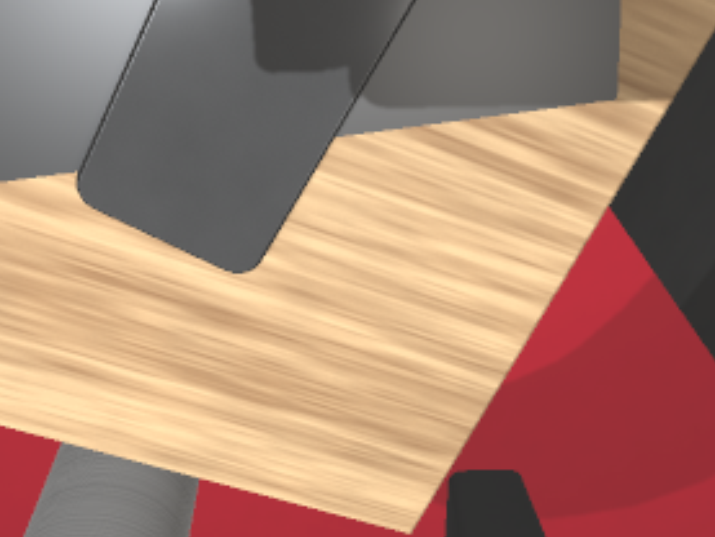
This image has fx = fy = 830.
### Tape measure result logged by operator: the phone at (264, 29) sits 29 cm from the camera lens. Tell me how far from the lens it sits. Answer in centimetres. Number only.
29

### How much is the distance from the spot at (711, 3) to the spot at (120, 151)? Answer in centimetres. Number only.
22

